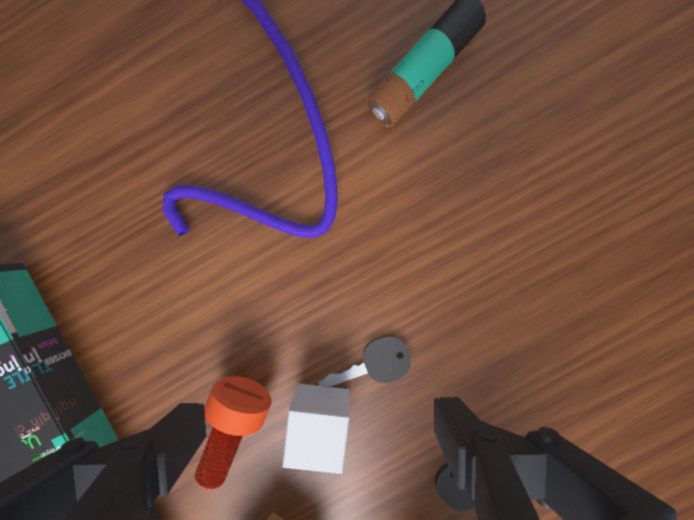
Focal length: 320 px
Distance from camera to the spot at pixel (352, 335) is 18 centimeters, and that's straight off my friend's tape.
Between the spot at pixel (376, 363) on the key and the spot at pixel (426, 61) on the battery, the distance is 15.4 centimeters.
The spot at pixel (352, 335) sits 18 centimeters from the camera.
